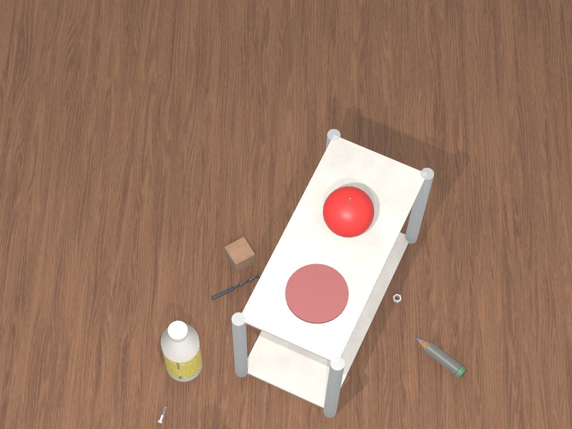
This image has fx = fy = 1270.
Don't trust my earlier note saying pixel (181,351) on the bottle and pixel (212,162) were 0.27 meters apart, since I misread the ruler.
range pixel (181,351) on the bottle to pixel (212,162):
0.41 meters
